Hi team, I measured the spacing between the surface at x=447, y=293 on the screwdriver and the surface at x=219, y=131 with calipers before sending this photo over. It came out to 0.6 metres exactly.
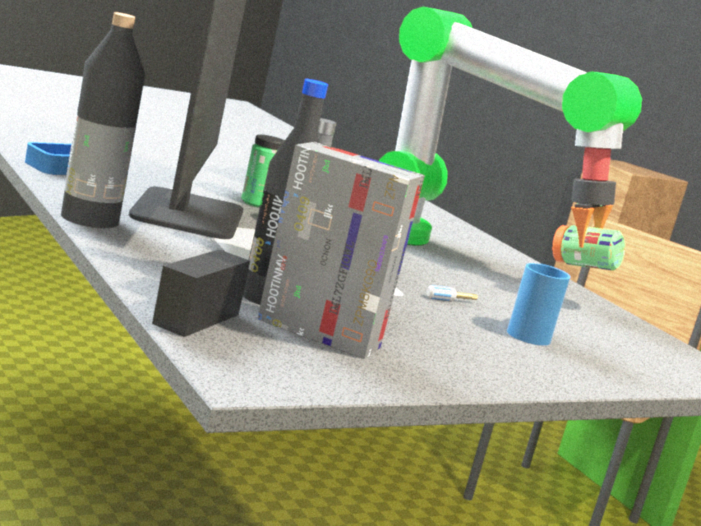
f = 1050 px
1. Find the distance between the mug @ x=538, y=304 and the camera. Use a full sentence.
The camera is separated from the mug @ x=538, y=304 by 1.49 metres.
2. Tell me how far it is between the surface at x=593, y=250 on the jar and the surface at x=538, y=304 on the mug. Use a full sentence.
The distance from the surface at x=593, y=250 on the jar to the surface at x=538, y=304 on the mug is 0.25 metres.
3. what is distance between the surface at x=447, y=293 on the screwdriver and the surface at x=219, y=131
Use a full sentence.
Between the surface at x=447, y=293 on the screwdriver and the surface at x=219, y=131, the distance is 0.6 metres.
